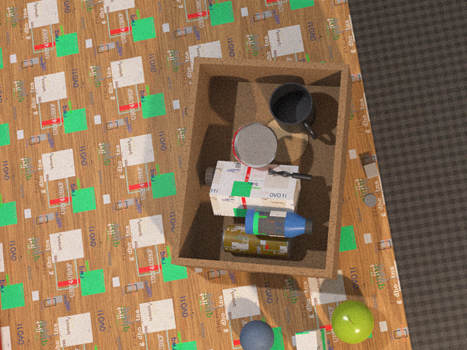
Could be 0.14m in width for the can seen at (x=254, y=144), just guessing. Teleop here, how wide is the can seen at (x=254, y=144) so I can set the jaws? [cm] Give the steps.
Distance from the camera ≈ 145.4 cm
Endpoints: (231, 147), (277, 142)
Size in the image = √((277 − 231)² + (147 − 142)²) = 46 px
Focal length ≈ 780 px
Real size = distance from the camera × size in the image ÷ focal length = 145.4 × 46 ÷ 780 = 8.6 cm
